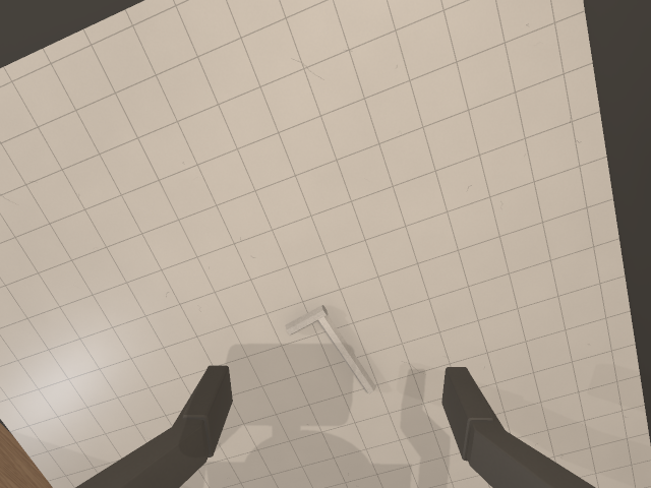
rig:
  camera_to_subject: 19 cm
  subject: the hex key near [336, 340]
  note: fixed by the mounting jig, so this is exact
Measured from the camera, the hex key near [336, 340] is 19 cm away.
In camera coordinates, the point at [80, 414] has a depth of 22 cm.
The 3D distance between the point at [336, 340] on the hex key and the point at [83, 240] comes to 14 cm.
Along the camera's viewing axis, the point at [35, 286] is 19 cm out.
